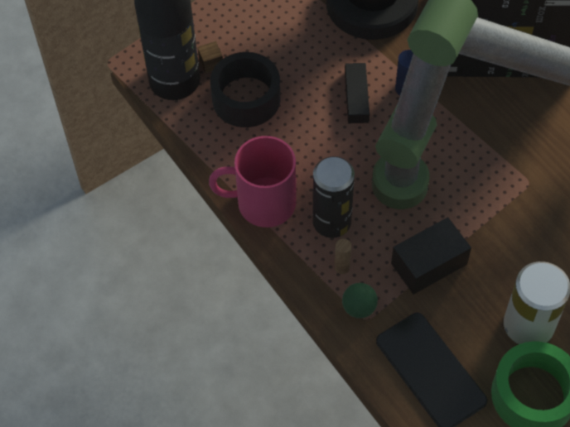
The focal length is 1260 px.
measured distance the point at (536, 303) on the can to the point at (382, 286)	23 cm
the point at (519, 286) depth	154 cm
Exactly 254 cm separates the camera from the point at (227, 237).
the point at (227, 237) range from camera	254 cm
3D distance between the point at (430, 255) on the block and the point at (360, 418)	78 cm
